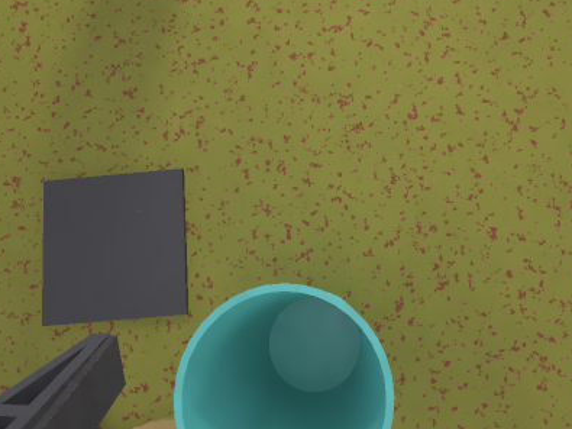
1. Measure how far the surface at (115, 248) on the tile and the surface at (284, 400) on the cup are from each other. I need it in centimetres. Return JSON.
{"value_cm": 13.6}
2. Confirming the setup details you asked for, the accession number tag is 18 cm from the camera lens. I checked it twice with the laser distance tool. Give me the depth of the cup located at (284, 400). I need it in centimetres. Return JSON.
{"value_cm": 26}
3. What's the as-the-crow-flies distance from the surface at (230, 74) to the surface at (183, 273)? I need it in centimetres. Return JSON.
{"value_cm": 12.7}
